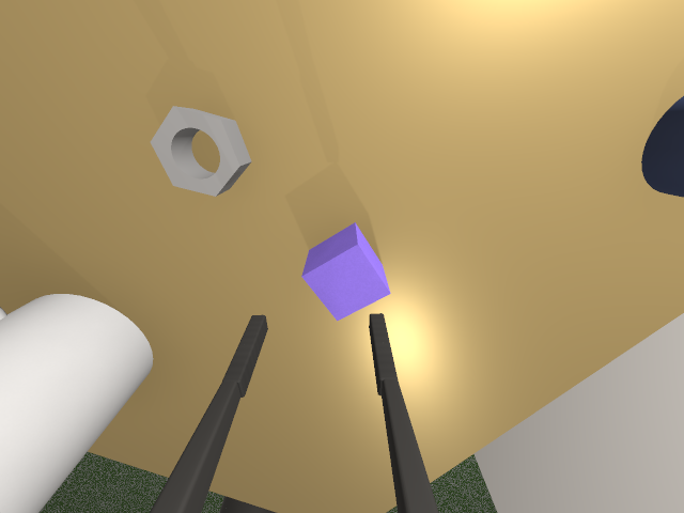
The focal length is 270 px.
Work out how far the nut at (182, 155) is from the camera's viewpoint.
Approximately 12.2 cm

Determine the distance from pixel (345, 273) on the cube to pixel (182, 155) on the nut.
Approximately 9 cm

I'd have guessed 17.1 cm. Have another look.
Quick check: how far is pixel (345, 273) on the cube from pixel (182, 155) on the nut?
Approximately 9 cm

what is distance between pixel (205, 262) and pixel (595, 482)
Approximately 58.4 cm

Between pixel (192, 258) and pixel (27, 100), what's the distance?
Approximately 9.6 cm

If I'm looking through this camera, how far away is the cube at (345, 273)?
Approximately 12.4 cm

